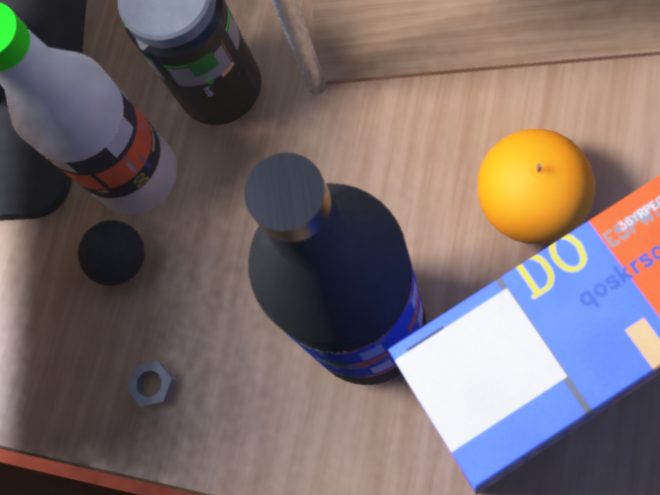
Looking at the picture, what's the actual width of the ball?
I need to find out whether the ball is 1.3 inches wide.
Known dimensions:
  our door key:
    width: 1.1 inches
1.6 inches
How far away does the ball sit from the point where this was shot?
25.7 inches
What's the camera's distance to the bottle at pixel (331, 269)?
17.1 inches
